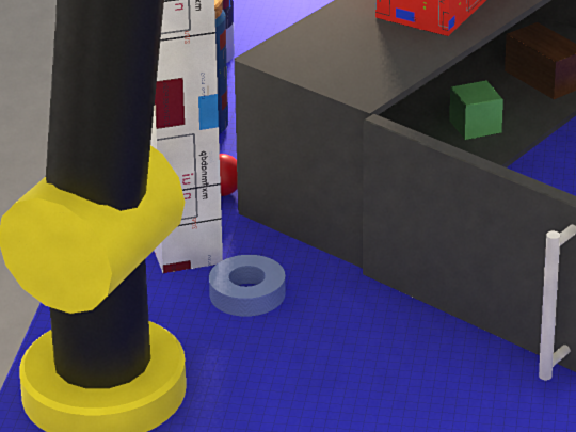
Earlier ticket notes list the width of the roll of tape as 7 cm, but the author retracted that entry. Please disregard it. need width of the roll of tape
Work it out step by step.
Distance ≈ 182.3 cm
Edges: (209, 285), (285, 285)
Span in pixels = 285 − 209 = 76 px
Focal length ≈ 2090 px
Actual span = distance × span in pixels ÷ focal length = 182.3 × 76 ÷ 2090 = 6.6 cm
